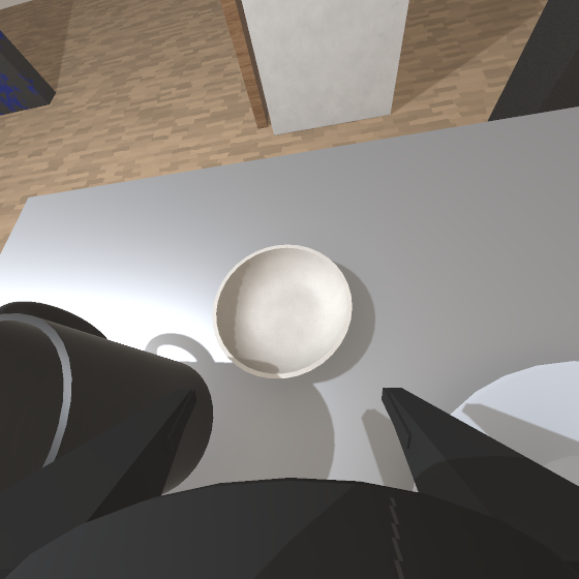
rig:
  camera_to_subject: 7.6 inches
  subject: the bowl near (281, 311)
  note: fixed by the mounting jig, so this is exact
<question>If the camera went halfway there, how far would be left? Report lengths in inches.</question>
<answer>3.8 inches</answer>
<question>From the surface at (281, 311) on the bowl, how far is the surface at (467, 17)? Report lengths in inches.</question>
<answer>approx. 87.6 inches</answer>
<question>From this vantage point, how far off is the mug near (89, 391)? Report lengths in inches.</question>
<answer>approx. 3.6 inches</answer>
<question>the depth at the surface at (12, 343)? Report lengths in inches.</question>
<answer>approx. 4.7 inches</answer>
